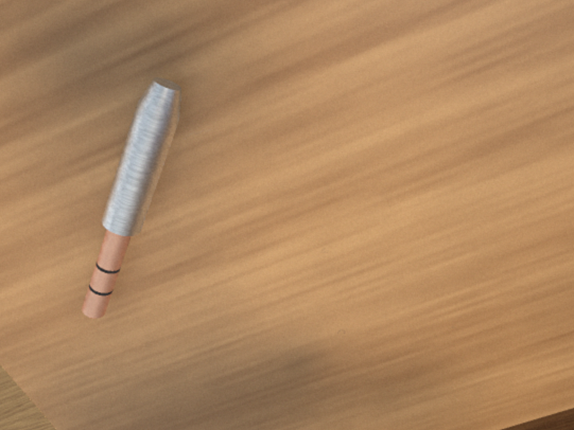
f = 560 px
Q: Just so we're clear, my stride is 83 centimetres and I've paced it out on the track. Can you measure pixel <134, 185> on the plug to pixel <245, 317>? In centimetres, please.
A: 5.3
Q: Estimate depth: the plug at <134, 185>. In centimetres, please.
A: 13.4
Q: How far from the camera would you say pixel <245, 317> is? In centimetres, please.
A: 16.4
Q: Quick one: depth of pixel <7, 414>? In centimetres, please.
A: 131.2
